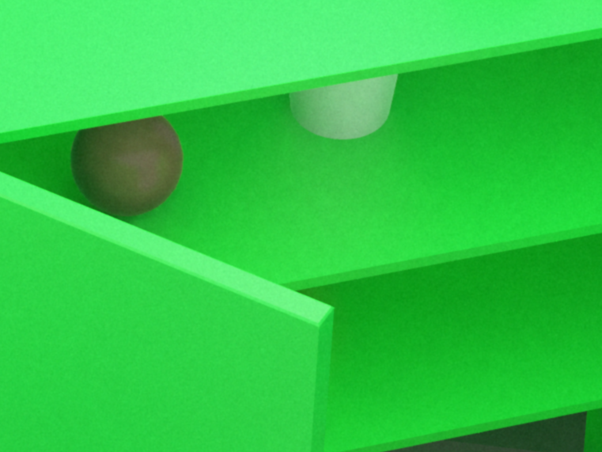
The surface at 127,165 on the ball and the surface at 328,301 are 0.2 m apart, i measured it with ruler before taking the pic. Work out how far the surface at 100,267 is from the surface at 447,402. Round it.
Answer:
0.3 m
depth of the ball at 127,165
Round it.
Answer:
1.5 m
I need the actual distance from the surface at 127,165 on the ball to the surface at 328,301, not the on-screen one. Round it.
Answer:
0.2 m
